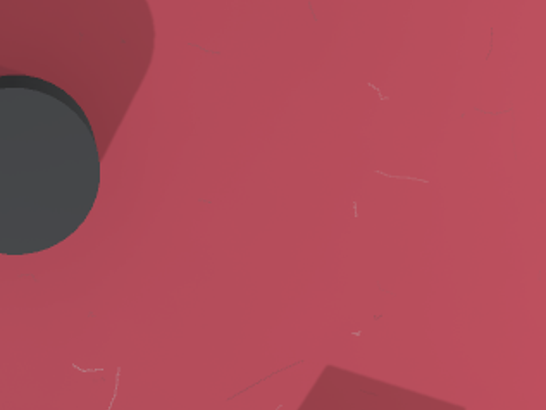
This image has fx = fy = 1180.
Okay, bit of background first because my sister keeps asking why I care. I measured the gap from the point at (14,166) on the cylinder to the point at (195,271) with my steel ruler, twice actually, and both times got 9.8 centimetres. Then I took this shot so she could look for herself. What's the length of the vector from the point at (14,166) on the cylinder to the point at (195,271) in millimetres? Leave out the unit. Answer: 98
